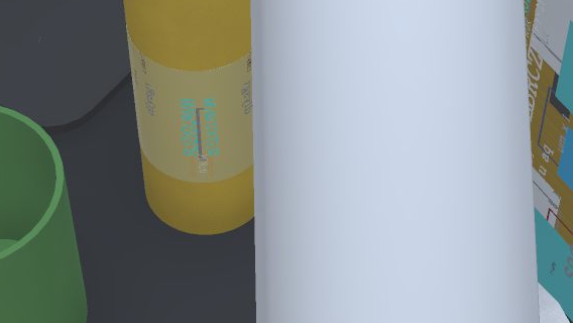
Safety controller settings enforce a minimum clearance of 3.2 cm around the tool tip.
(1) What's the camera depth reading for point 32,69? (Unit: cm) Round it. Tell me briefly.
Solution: It's roughly 80 cm from the lens.
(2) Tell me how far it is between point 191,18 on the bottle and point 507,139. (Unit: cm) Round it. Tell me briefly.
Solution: Around 31 cm, point to point.
